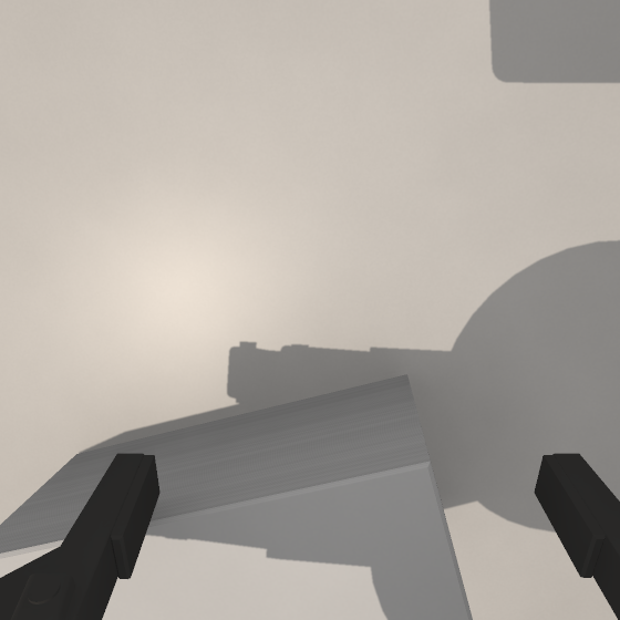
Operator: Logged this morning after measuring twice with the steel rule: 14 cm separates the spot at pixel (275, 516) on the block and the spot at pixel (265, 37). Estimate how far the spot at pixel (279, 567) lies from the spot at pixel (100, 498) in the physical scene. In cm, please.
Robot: roughly 4.7 centimetres
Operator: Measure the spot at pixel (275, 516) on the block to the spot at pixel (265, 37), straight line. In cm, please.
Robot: 14 centimetres
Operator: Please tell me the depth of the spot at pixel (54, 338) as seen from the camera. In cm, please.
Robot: roughly 19.1 centimetres
